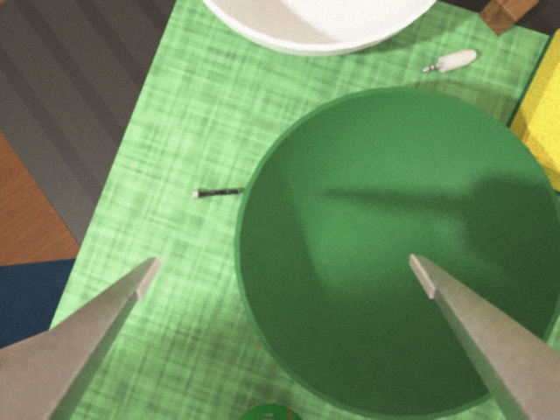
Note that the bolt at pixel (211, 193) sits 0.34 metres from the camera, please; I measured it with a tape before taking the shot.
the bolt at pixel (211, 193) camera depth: 0.34 metres
